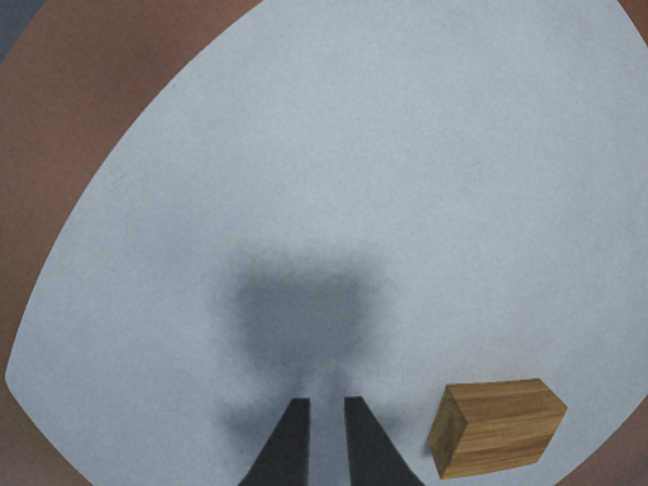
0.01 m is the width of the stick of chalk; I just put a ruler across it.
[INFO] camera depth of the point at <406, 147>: 0.116 m
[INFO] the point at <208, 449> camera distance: 0.145 m
